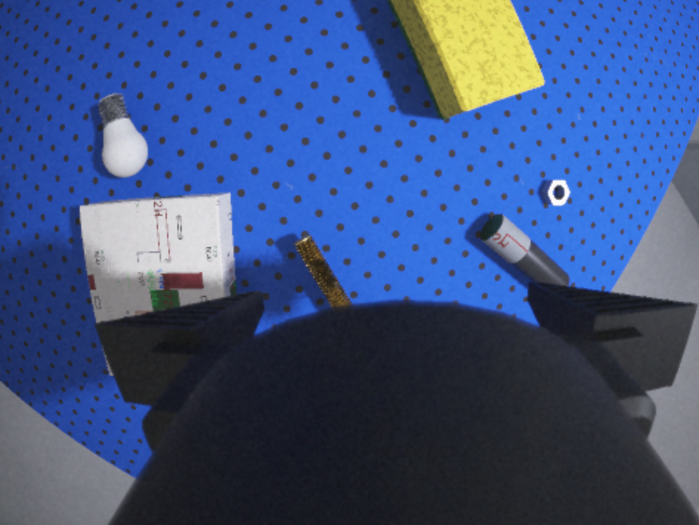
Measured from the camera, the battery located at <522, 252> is 214mm away.
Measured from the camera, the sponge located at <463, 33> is 163mm away.
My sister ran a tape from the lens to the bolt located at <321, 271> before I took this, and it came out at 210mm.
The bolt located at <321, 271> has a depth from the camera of 210mm.
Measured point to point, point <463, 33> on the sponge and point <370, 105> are 69mm apart.
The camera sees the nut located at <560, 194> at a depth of 227mm.
